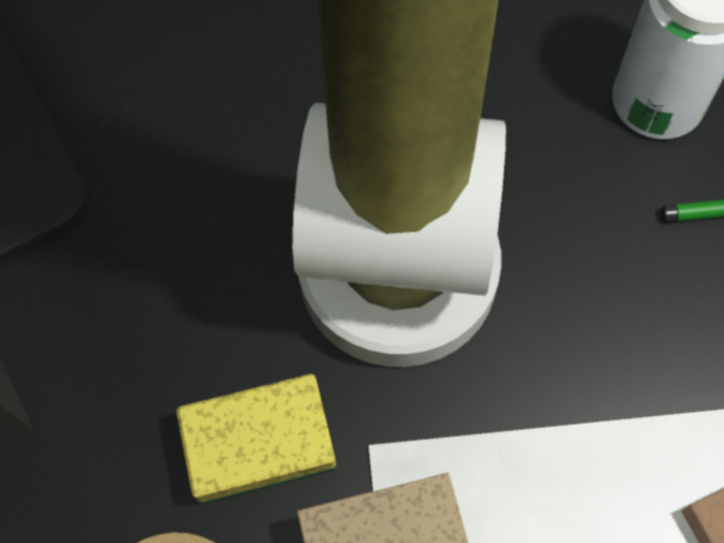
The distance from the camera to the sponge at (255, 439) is 64.8 centimetres.
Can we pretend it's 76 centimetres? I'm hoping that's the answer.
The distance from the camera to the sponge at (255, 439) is 64.8 centimetres.
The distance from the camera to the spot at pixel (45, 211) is 72.6 centimetres.
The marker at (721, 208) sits 71.6 centimetres from the camera.
